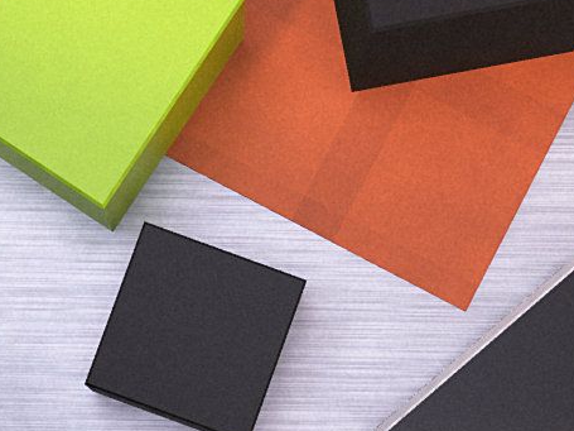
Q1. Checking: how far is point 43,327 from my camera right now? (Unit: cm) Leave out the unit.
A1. 55.2

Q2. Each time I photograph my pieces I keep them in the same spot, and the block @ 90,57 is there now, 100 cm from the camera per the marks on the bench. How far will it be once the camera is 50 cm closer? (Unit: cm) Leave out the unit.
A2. 50

